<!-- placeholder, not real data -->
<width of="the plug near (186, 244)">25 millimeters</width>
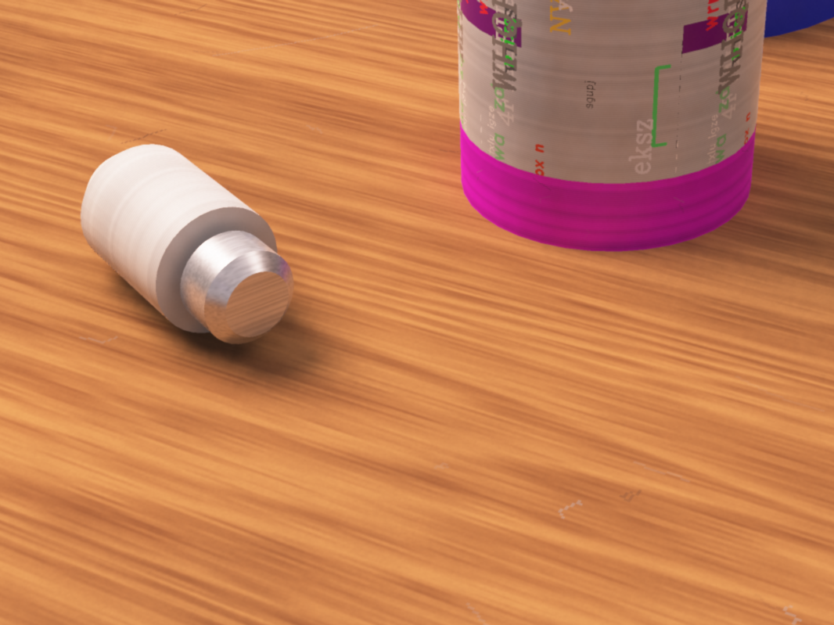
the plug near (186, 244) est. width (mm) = 24
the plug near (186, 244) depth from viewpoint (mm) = 304
